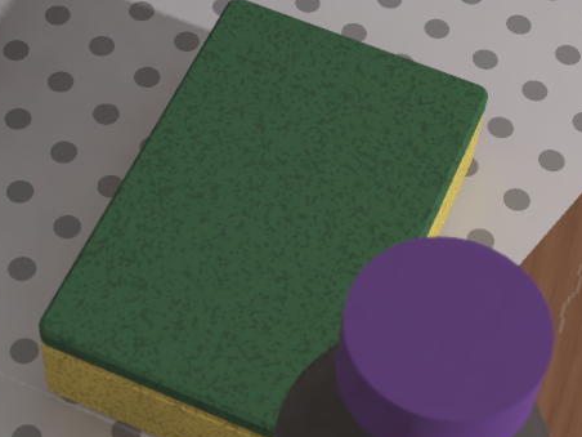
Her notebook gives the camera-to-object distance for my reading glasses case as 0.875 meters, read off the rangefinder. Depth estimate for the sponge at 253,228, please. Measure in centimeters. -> I'd say 37.5cm.
